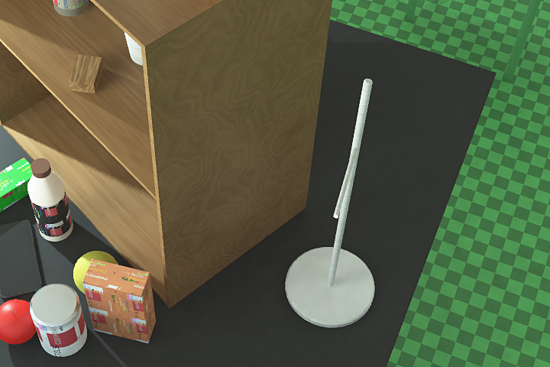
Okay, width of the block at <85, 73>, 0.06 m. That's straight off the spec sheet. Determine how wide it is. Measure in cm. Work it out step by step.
Actual size = 6.0 cm, as given
So the width is 6.0 cm.
